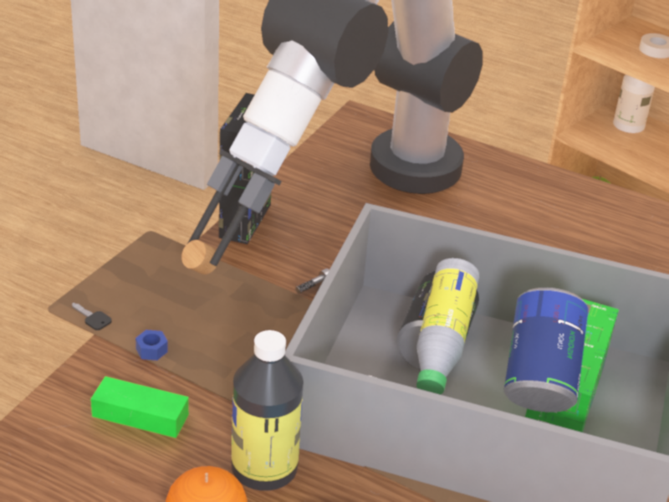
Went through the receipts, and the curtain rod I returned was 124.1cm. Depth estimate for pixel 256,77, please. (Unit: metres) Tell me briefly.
Roughly 3.73 m.
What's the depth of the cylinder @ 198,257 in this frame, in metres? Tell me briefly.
Depth: 1.42 m.
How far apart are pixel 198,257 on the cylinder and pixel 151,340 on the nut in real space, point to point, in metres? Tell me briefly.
Around 0.11 m.
